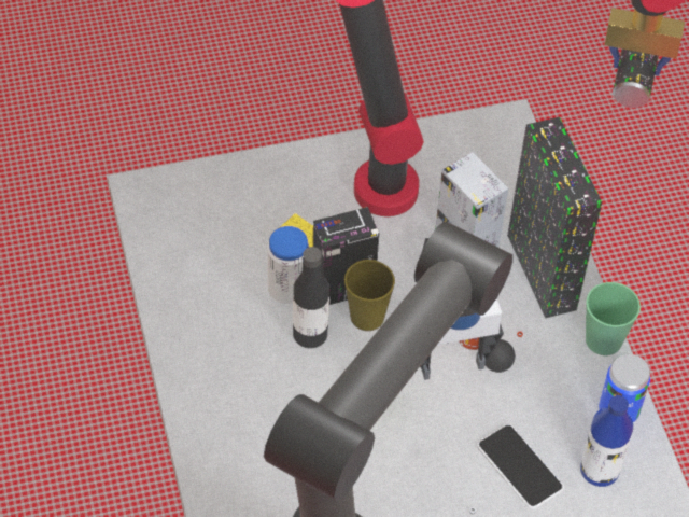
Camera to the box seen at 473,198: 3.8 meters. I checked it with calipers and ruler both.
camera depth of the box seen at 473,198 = 3.8 meters
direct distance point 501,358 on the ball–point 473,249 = 0.52 meters
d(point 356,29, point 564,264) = 0.66 meters
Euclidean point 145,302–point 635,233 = 2.08 meters
